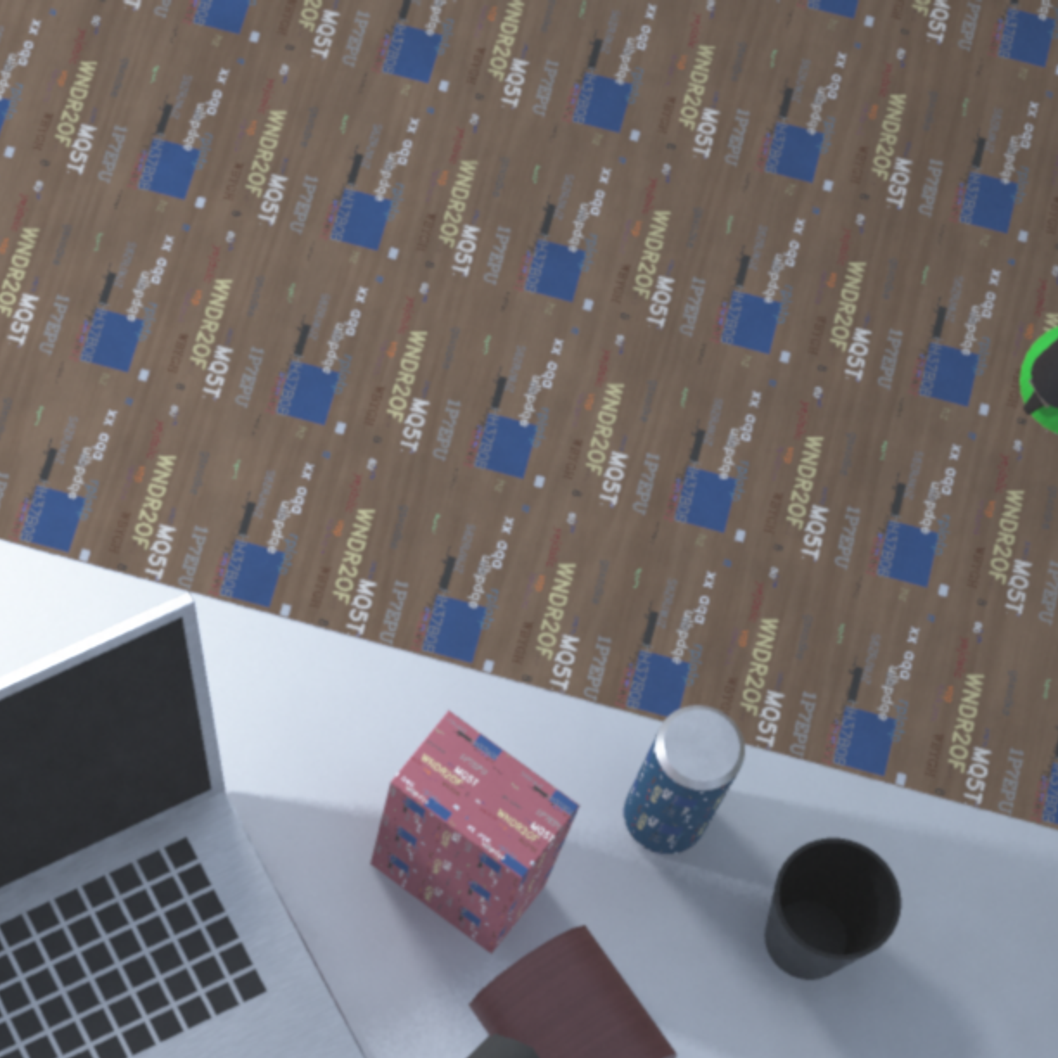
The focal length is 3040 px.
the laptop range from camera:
1.87 metres
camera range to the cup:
1.9 metres
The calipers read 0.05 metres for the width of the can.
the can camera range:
1.76 metres
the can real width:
0.05 metres
